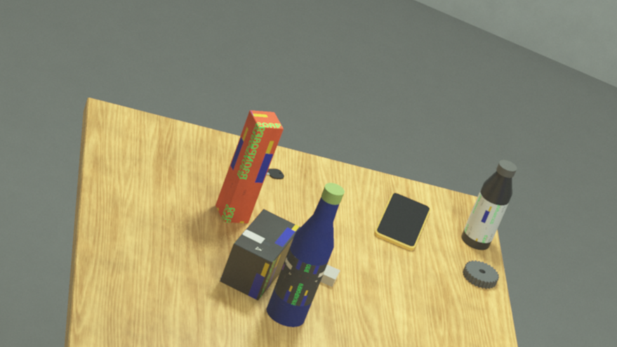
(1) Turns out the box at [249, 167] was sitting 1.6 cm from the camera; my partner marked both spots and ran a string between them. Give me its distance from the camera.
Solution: I think there's been a mix-up: it looks like 378 cm, not 1.6 cm.
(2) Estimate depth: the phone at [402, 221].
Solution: Looks like 398 cm.
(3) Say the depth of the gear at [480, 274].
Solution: 391 cm.
